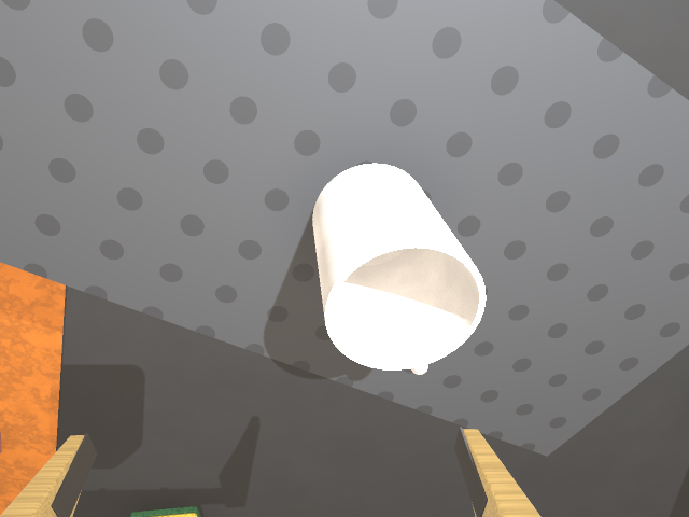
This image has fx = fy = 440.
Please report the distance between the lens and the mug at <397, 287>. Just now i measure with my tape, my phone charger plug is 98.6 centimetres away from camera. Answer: The mug at <397, 287> has a depth from the camera of 28 centimetres.
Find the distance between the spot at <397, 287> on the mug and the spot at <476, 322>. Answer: Taking depth into account, the spot at <397, 287> on the mug and the spot at <476, 322> are 7.1 centimetres apart.
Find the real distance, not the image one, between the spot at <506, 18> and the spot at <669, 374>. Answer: In the real scene, the spot at <506, 18> and the spot at <669, 374> are separated by 33.9 centimetres, point to point.
